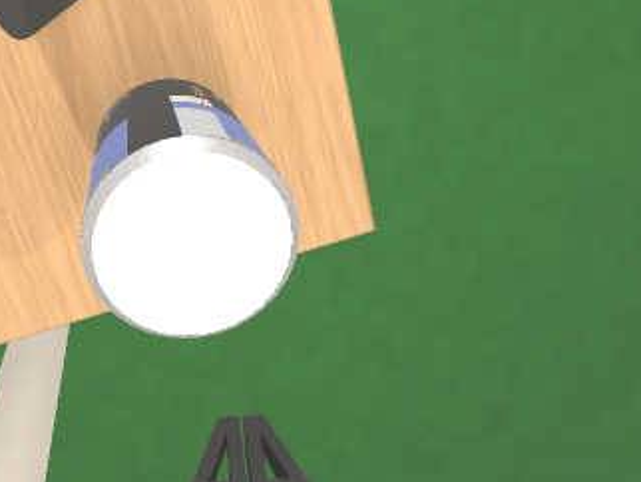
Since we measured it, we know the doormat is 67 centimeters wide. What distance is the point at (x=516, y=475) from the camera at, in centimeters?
About 150.7 centimeters.
